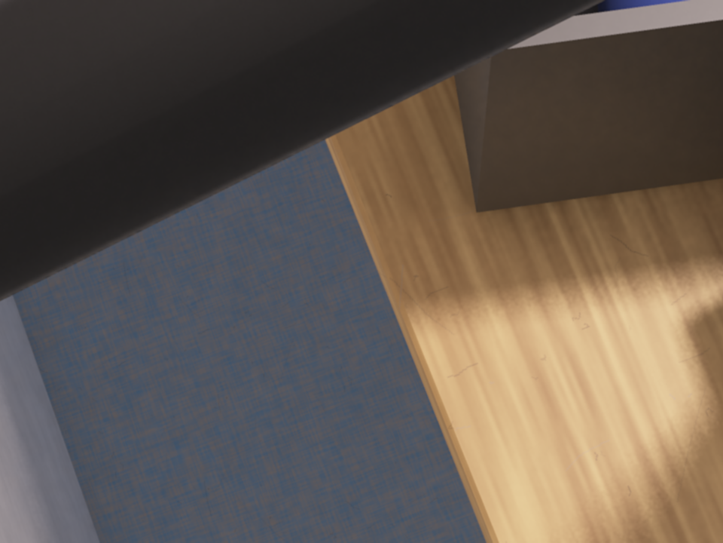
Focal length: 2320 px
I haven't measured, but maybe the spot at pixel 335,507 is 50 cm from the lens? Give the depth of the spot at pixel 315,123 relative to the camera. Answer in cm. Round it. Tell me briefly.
44 cm or so.
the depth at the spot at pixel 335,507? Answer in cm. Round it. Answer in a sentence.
The spot at pixel 335,507 sits about 182 cm away.
